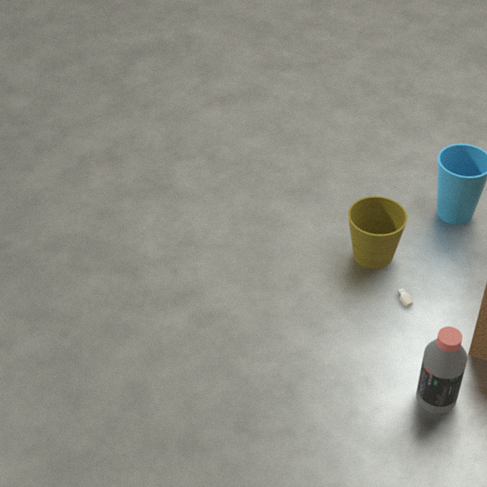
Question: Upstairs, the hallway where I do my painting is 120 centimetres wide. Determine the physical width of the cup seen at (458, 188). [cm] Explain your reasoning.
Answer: Distance ≈ 129.9 cm
Opposite edges: (437, 183), (484, 184)
Apparent size = √((484 − 437)² + (184 − 183)²) = 47 px
Focal length ≈ 830 px
Physical size = distance × apparent size ÷ focal length = 129.9 × 47 ÷ 830 = 7.4 cm
